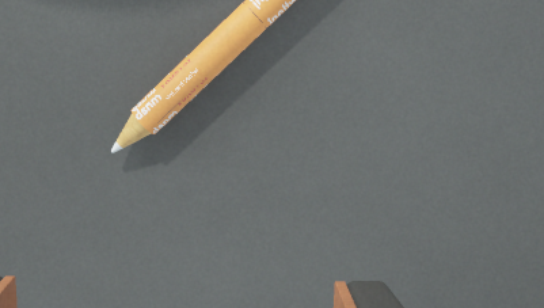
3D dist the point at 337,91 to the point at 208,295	83 mm
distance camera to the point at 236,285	221 mm
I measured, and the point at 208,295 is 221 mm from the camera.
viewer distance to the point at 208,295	221 mm
